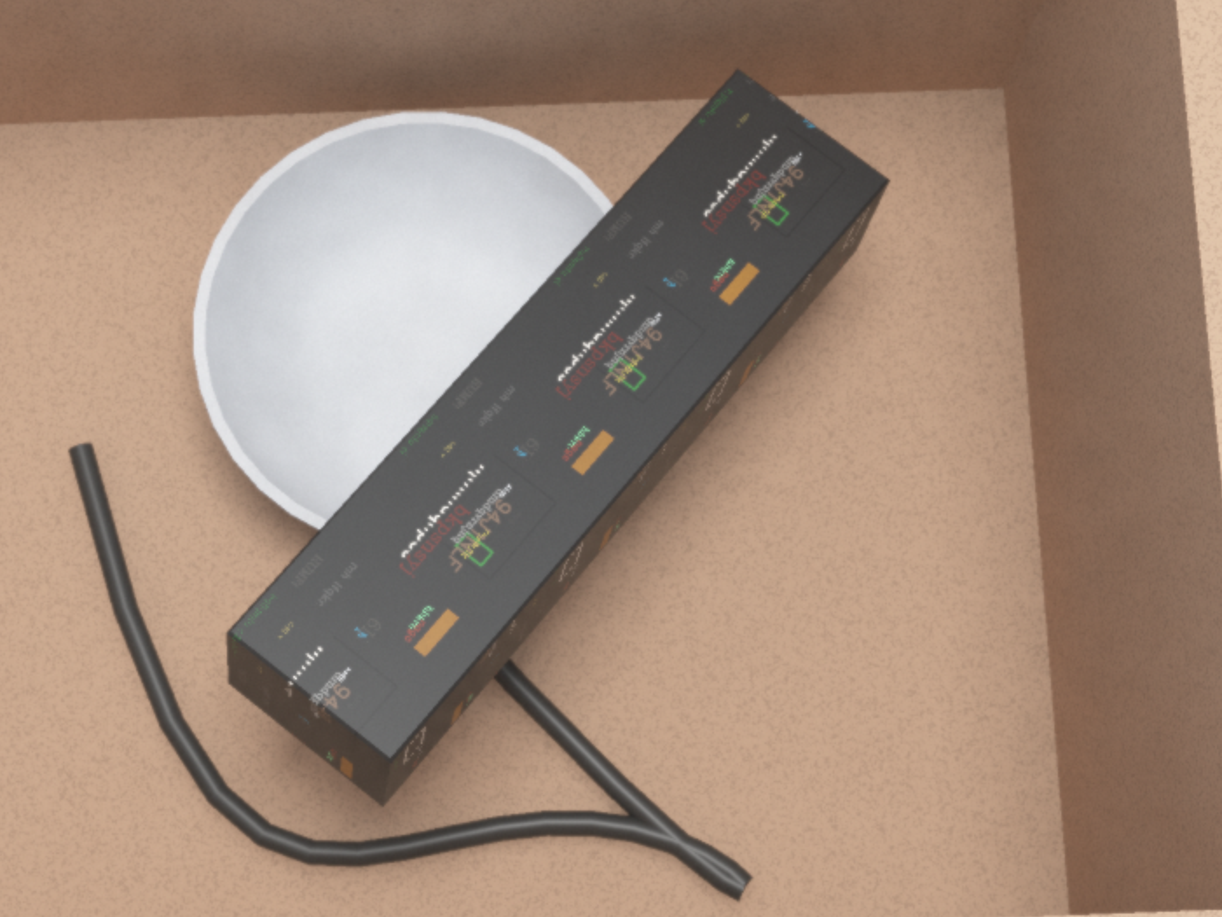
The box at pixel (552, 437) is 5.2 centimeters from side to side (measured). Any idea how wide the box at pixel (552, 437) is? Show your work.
True span = 5.2 cm, as given
Answer: 5.2 cm
